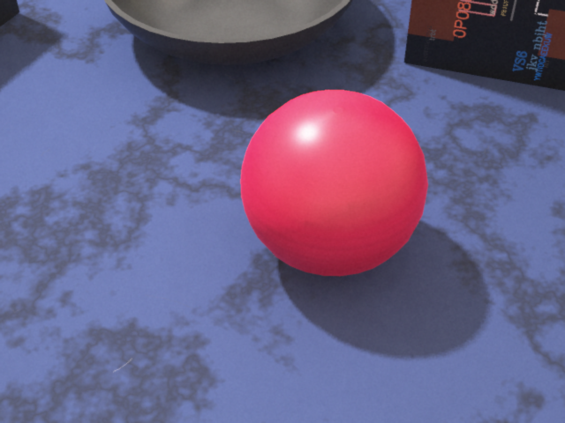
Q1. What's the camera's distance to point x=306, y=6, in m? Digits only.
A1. 0.439

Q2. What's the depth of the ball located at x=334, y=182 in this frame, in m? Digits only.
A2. 0.273

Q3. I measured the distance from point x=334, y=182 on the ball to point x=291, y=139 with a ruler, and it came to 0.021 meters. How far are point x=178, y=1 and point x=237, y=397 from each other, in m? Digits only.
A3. 0.243

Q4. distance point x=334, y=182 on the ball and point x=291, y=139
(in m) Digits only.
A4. 0.021

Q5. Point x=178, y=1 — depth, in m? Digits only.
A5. 0.449

